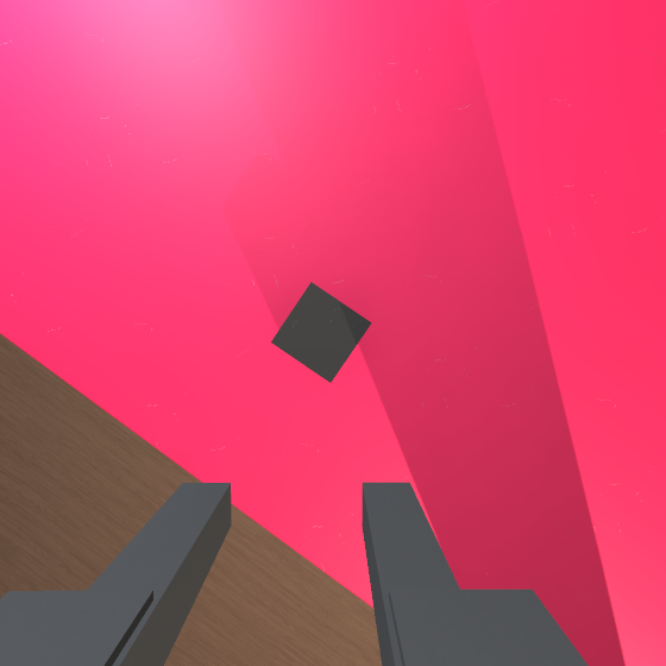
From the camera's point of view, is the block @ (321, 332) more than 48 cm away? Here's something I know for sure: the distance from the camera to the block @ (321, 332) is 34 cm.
no
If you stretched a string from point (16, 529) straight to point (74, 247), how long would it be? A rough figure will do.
188 cm
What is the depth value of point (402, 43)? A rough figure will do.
39 cm
